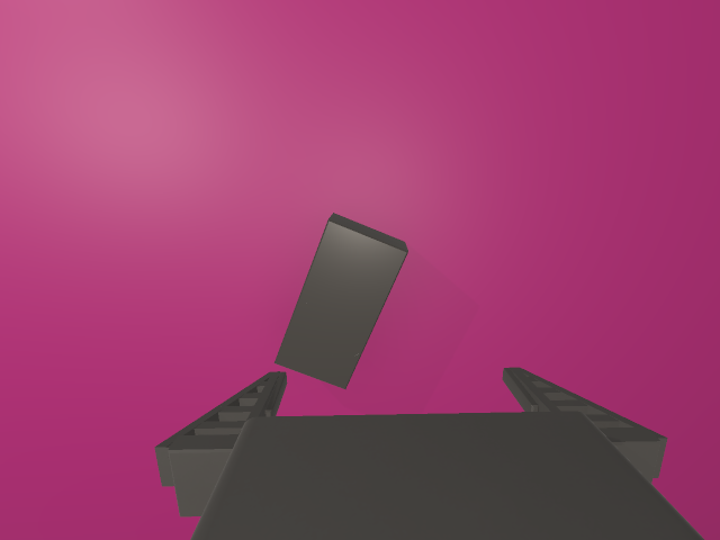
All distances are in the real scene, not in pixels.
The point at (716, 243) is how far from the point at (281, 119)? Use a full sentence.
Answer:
A straight line from the point at (281, 119) to the point at (716, 243) would be 279 mm long.
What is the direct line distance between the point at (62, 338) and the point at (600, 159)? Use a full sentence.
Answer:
The segment joining the point at (62, 338) and the point at (600, 159) has a length of 380 mm.
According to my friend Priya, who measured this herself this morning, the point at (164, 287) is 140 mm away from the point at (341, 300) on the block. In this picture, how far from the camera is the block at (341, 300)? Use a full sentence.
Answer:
The block at (341, 300) is at a depth of 237 mm.
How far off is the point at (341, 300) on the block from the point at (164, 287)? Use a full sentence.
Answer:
A straight line from the point at (341, 300) on the block to the point at (164, 287) would be 140 mm long.
